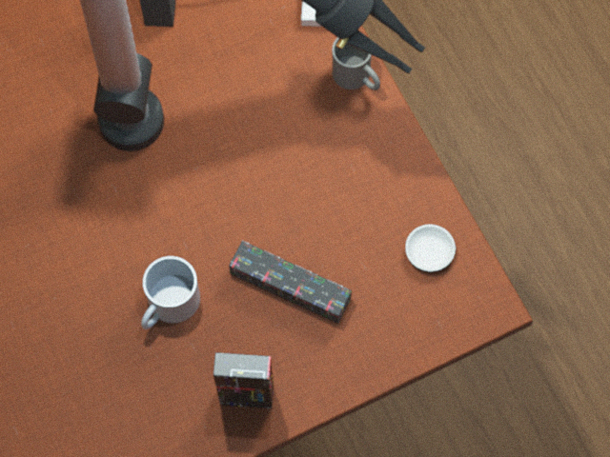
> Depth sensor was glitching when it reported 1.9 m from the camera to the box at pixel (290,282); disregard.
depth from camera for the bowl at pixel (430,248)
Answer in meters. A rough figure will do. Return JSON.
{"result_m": 2.7}
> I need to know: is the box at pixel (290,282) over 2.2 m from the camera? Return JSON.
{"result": true}
